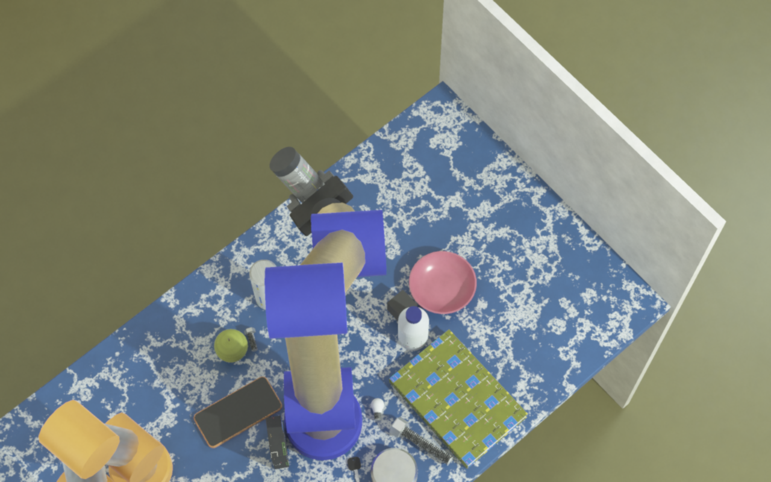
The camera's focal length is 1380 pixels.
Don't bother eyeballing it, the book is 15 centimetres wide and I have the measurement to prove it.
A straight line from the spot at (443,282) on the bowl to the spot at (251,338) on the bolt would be 38 centimetres long.
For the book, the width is 15 centimetres.
